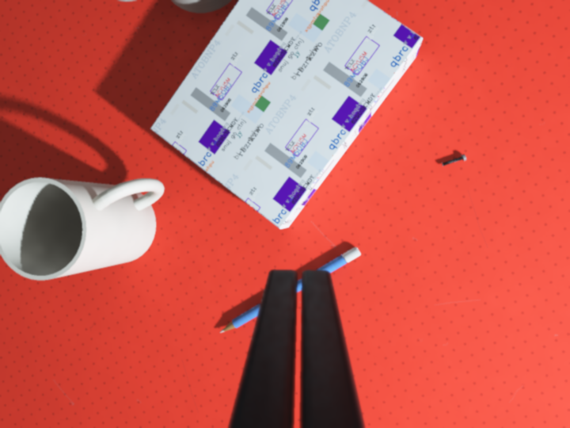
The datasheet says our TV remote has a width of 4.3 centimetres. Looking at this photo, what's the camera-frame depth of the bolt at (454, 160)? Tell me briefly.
Close to 38.1 centimetres.

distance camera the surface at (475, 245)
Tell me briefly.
Approximately 38.3 centimetres.

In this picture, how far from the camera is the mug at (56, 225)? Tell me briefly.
Approximately 39.6 centimetres.

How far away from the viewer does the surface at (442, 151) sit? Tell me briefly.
38.6 centimetres.

